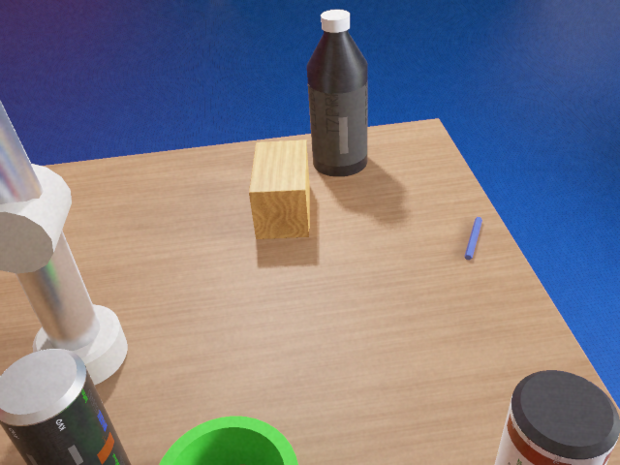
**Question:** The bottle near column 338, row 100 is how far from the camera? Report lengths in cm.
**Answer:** 66 centimeters

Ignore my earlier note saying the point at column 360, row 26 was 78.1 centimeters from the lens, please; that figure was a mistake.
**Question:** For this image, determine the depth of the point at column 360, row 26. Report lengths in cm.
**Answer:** 276.3 centimeters

